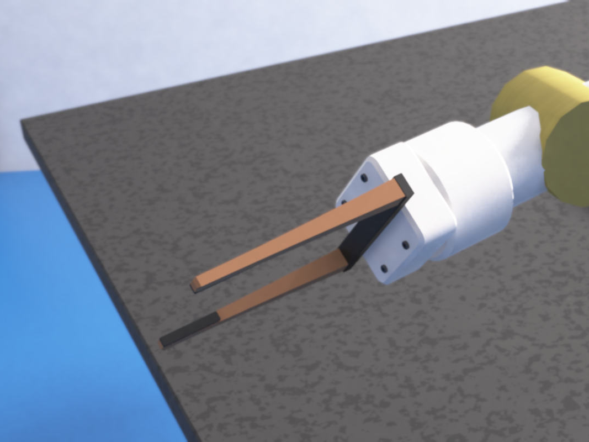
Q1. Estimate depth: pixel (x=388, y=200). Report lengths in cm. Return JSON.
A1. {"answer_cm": 63.6}

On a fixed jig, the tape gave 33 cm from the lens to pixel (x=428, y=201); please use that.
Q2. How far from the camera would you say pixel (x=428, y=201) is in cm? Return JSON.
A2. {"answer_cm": 33}

